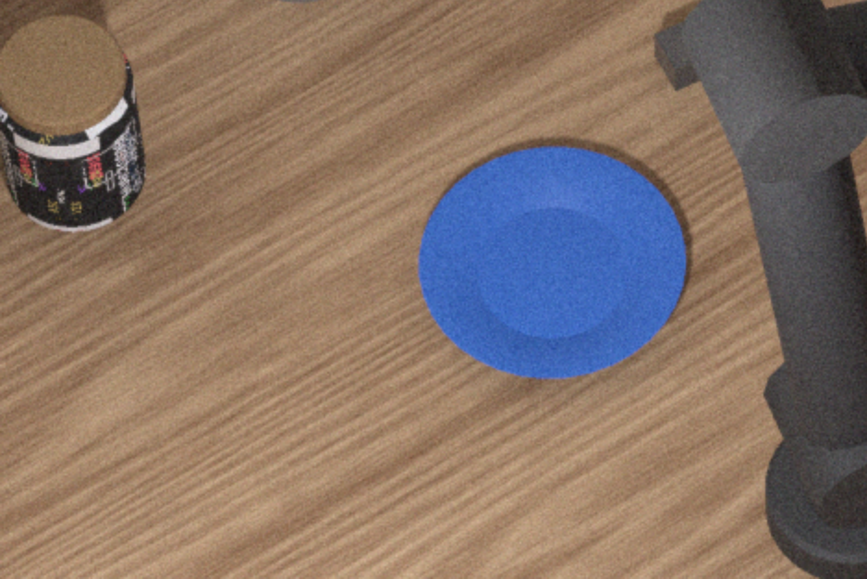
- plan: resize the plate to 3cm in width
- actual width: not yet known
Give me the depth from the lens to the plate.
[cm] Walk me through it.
Real span ≈ 16.6 cm
Edge pixels: (419, 273), (685, 251)
Span in the image = √((685 - 419)² + (273 - 251)²) = 267 px
Focal length ≈ 7480 px
Depth = focal length · real span / span in the image = 7480 · 16.6 / 267 = 465.0 cm
